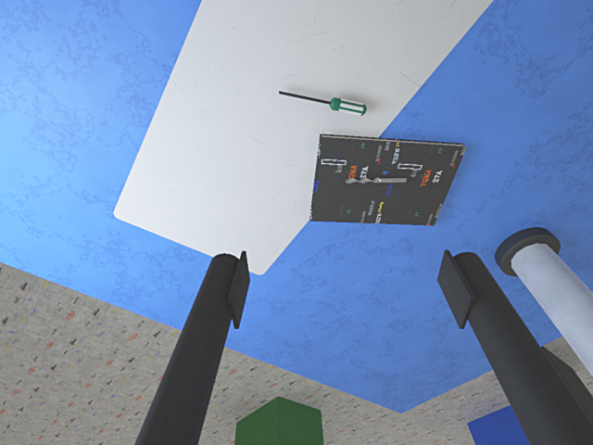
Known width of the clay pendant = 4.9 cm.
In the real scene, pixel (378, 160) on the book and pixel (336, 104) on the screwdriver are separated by 9 cm, point to point.
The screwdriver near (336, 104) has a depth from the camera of 35.2 cm.
